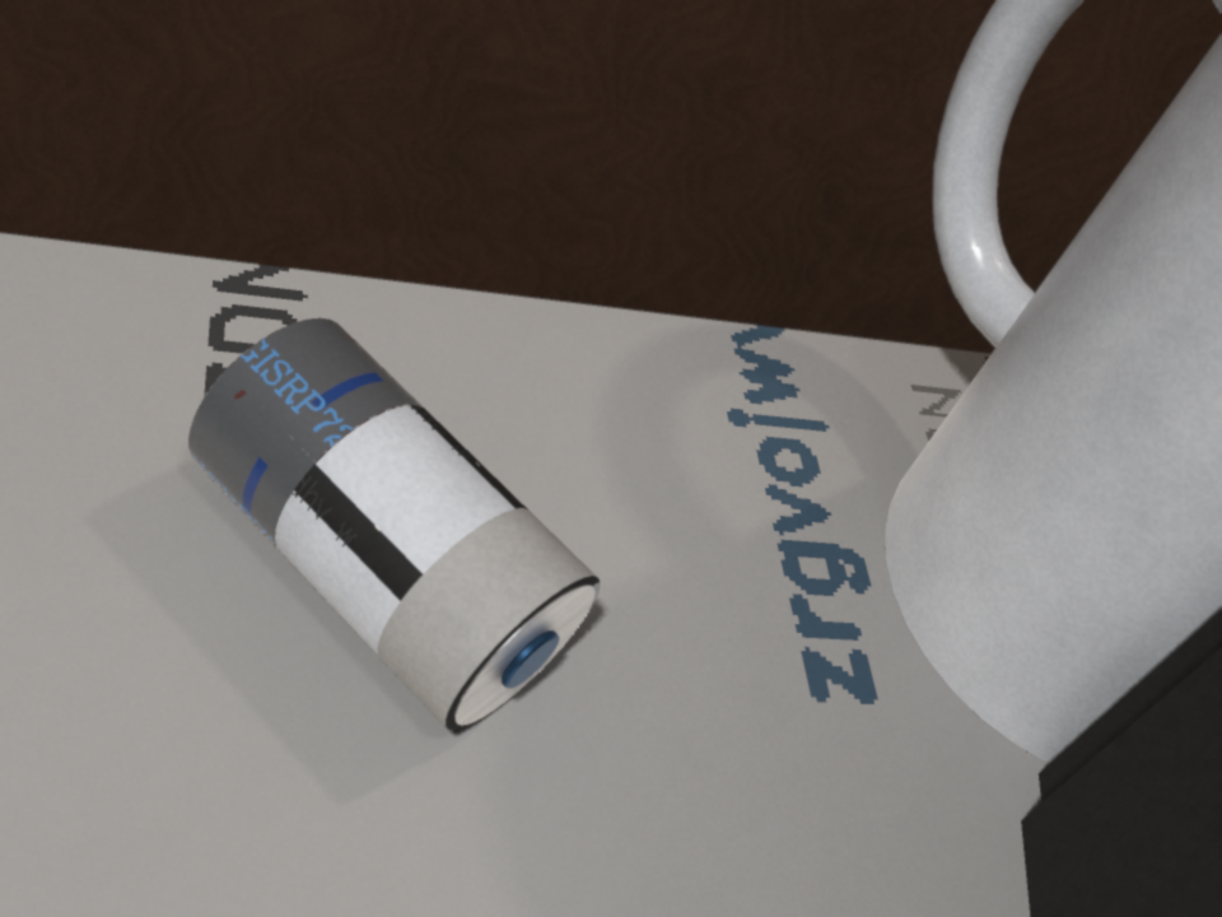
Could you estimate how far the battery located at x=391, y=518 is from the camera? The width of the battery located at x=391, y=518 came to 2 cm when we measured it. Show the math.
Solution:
Actual span ~ 2.0 cm (from the question)
Endpoints: (315, 588), (460, 443)
Span in the image = sqrt((460 - 315)**2 + (588 - 443)**2) = 205 px
Focal length ~ 1450 px
Depth = focal length * actual span / span in the image = 1450 * 2.0 / 205 = 14.1 cm
